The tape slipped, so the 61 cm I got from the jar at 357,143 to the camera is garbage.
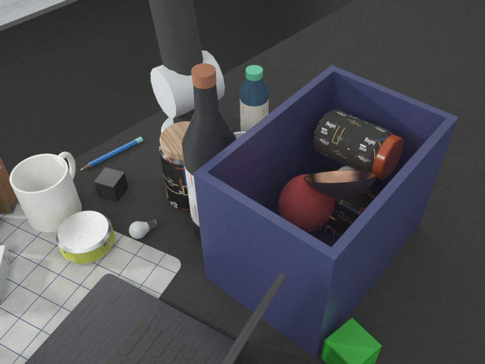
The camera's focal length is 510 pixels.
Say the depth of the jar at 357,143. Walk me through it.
Actual size ≈ 12.5 cm
Endpoints: (316, 127), (398, 160)
Size in the image = √((398 − 316)² + (160 − 127)²) = 88 px
Distance = focal length × actual size ÷ size in the image = 510 × 12.5 ÷ 88 = 72.4 cm
